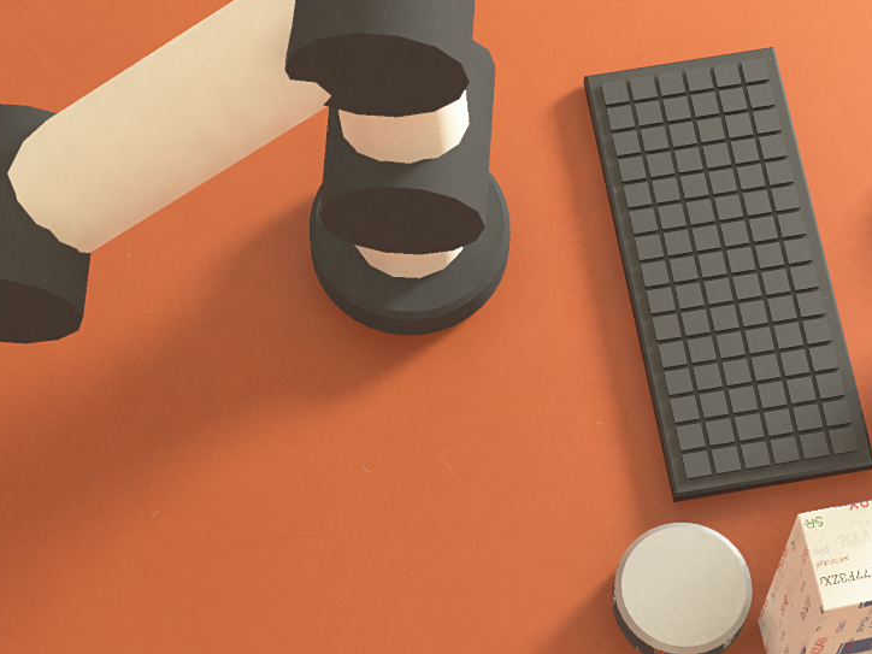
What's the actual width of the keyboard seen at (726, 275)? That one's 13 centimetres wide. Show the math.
Actual span = 13.0 cm (given)
No estimate is needed, so the answer is 13.0 cm.
